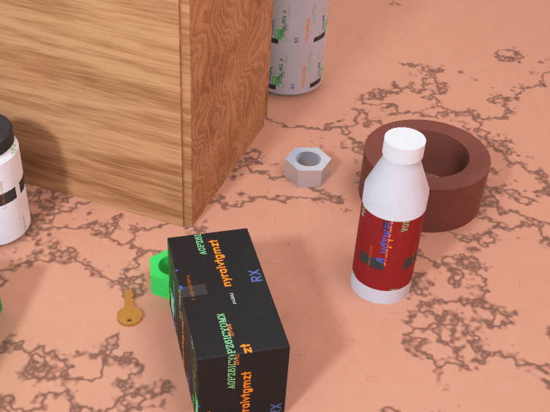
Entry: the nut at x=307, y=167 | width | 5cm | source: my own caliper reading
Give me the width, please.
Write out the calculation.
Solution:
Actual size = 5.0 cm, as given
There's nothing to calculate: the width is 5.0 cm.
